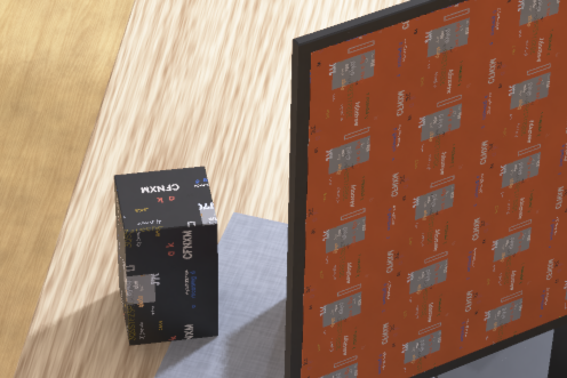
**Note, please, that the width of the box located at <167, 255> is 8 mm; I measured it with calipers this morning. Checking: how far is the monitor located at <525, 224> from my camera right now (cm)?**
164 centimeters

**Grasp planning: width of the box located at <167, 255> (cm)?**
I think there's been a mix-up: it looks like 8 centimeters, not 8 mm.

